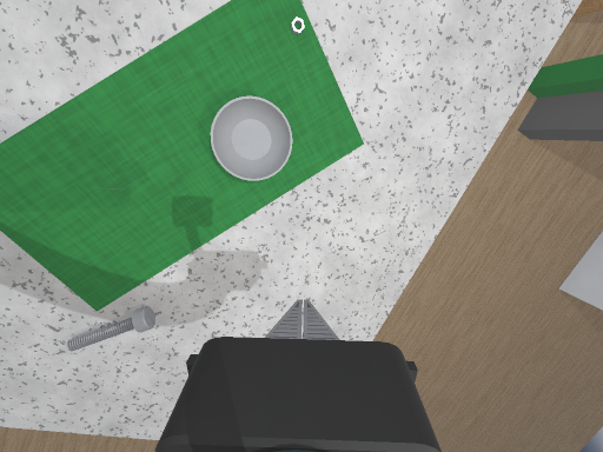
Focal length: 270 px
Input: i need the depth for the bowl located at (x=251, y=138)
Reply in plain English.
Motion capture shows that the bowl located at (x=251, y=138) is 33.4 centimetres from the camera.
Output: That's given as 33.4 centimetres.
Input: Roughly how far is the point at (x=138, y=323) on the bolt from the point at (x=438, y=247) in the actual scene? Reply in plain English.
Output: Straight line: 134.1 centimetres.
